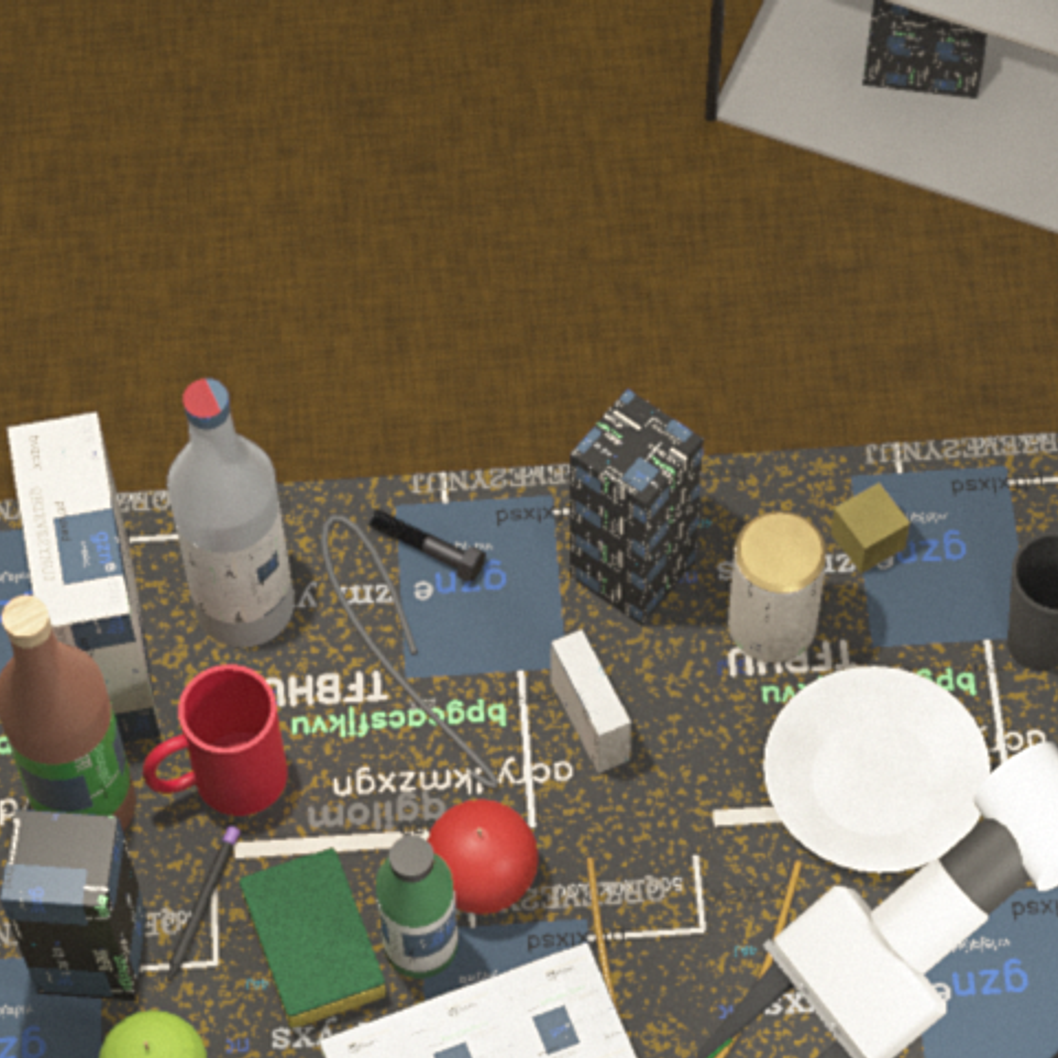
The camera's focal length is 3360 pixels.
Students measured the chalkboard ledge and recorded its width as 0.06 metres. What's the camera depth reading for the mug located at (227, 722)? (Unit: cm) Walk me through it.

Real size ~ 8.7 cm
Endpoints: (181, 719), (287, 772)
Size in the image = sqrt((287 - 181)**2 + (772 - 719)**2) = 119 px
Distance from the camera = focal length * real size / size in the image = 3360 * 8.7 / 119 = 245.6 cm
